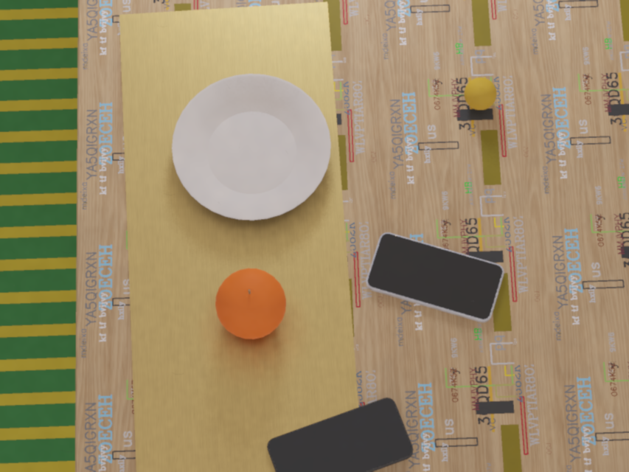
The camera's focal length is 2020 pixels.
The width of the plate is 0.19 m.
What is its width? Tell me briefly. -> 0.19 m wide.
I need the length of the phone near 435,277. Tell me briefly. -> 0.15 m.
